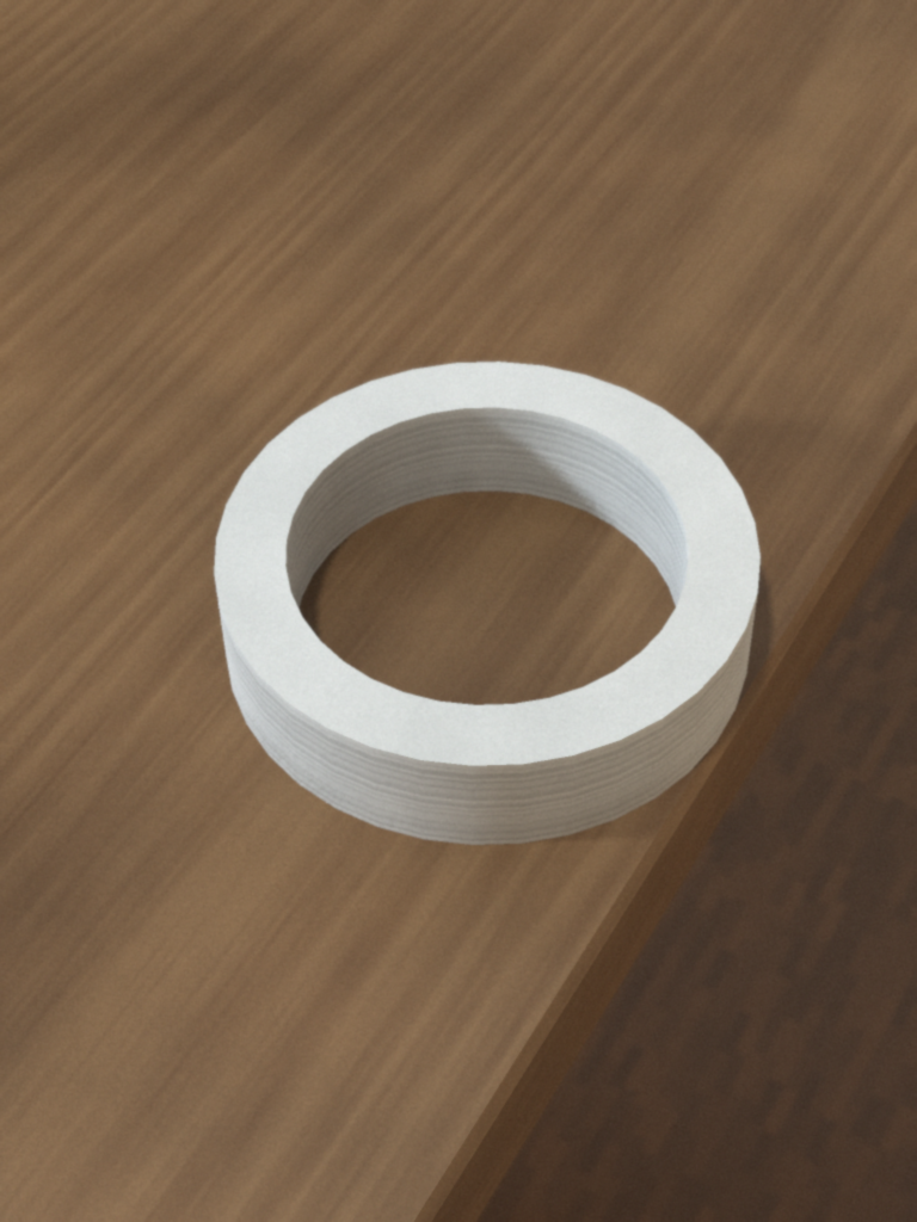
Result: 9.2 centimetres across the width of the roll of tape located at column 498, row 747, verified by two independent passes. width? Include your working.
Physical size = 9.2 cm (given)
Answer: 9.2 cm
